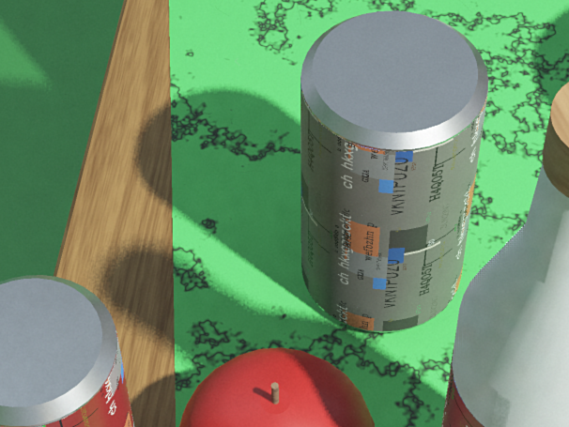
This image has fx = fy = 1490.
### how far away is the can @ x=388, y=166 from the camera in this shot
roughly 51.1 cm

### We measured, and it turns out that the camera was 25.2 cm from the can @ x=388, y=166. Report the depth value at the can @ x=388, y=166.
25.2 cm

